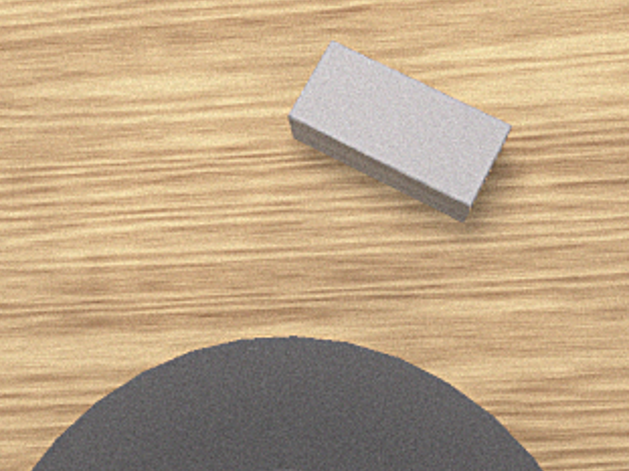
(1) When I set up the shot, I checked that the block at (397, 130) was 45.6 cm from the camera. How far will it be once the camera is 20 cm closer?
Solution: 25.6 cm
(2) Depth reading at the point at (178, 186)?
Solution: 49.4 cm
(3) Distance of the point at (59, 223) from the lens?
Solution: 49.4 cm
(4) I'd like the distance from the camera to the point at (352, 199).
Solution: 48.8 cm
